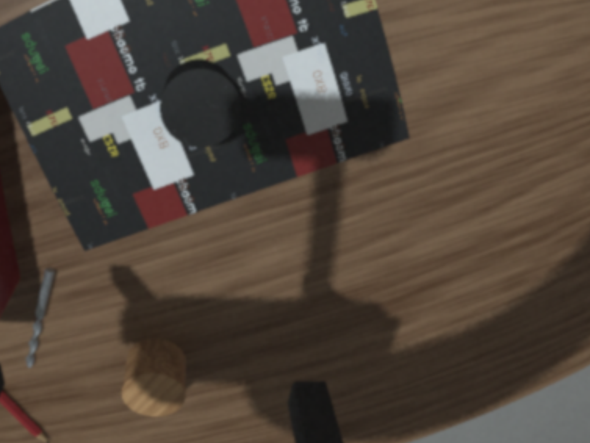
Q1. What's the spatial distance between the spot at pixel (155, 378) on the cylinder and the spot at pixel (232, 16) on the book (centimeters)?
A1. Estimated: 20 cm.

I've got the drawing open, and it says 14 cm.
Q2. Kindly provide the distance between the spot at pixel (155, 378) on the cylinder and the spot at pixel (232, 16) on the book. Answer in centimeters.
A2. It comes to 14 cm.

